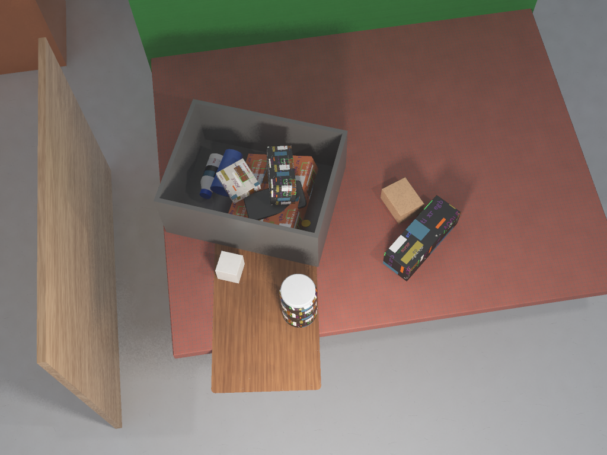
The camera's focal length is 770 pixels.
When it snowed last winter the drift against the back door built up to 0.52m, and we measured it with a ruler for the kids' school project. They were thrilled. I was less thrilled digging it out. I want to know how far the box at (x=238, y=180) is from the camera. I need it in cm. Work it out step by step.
True size ≈ 7.8 cm
Endpoints: (224, 189), (251, 172)
Size in pixels = √((251 - 224)² + (189 - 172)²) = 32 px
Distance = focal length × true size / size in pixels = 770 × 7.8 / 32 = 187.7 cm
